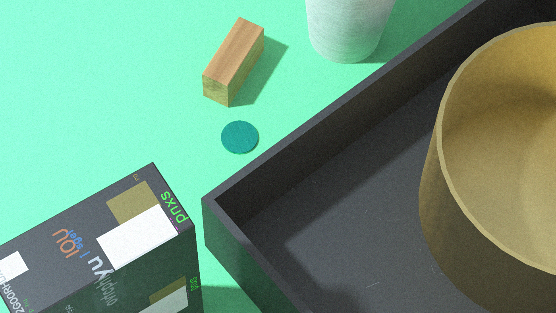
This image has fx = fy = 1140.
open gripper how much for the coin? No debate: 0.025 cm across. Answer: That 0.025 cm doesn't fit this picture. I'd estimate 0.025 m.
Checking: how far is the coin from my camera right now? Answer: About 0.768 m.
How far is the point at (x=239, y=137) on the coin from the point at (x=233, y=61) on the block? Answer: About 0.051 m.
